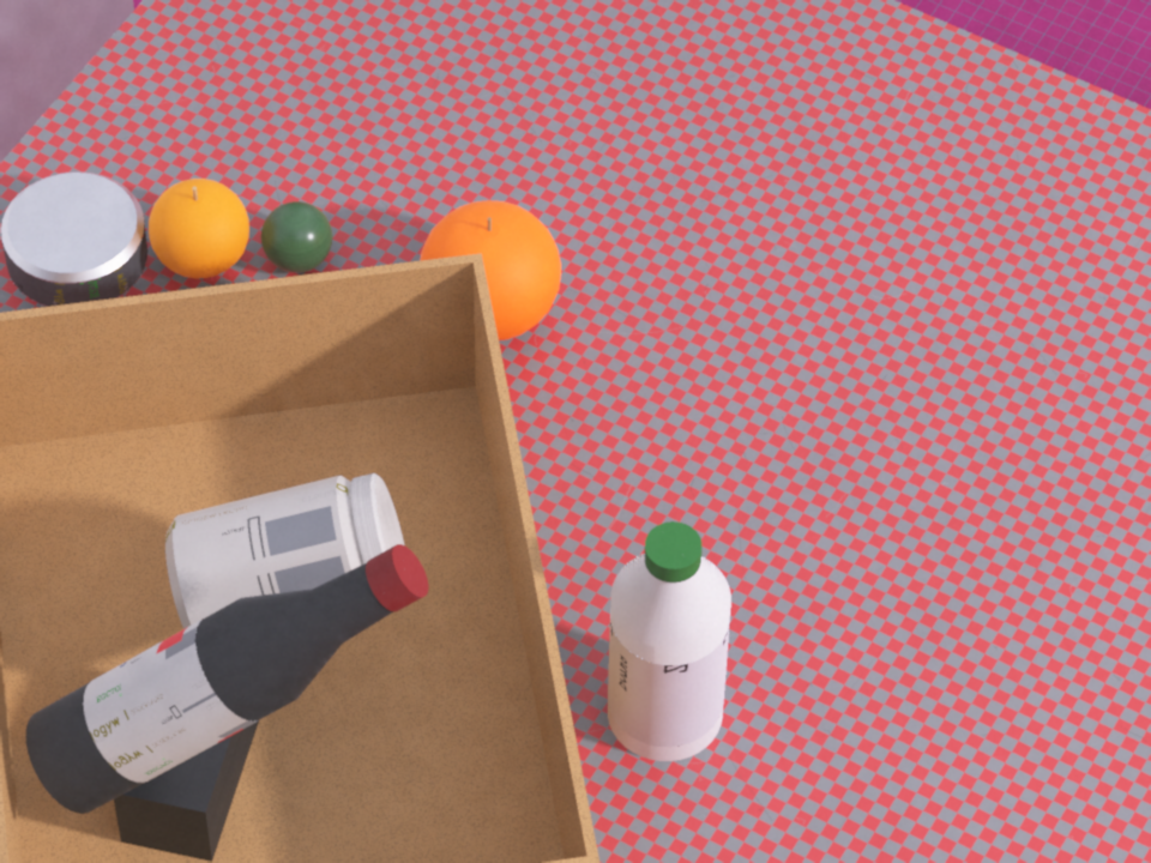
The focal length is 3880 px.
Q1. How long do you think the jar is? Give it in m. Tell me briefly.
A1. The longest visible dimension of the jar is 0.13 m.

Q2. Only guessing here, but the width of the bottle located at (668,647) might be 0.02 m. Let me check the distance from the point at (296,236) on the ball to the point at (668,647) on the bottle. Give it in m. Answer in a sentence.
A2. Between the point at (296,236) on the ball and the point at (668,647) on the bottle, the distance is 0.41 m.

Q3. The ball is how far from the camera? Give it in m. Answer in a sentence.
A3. The ball has a depth from the camera of 2.3 m.

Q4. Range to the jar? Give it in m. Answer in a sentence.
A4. The distance from the camera to the jar is 2.06 m.

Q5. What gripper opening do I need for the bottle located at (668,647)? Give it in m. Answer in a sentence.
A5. The true width of the bottle located at (668,647) is 0.06 m.

